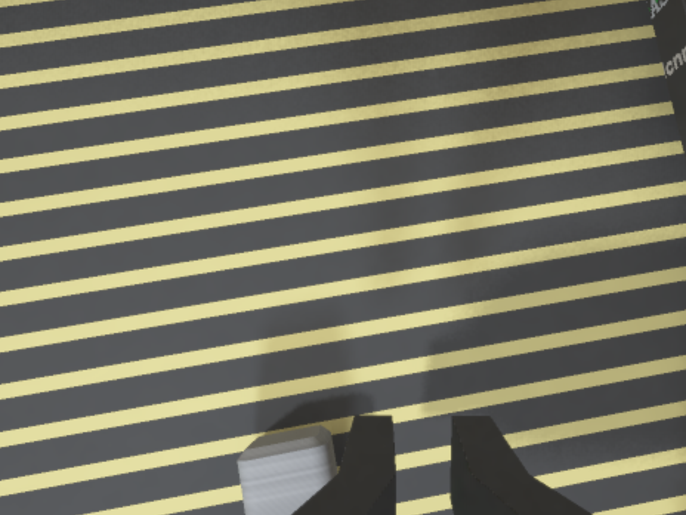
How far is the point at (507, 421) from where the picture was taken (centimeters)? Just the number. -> 18.4
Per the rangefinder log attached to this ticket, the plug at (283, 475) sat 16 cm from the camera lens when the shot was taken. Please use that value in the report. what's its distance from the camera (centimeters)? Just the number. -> 16
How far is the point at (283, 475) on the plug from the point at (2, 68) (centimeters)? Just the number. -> 17.2
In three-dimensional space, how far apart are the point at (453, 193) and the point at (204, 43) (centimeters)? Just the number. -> 10.5
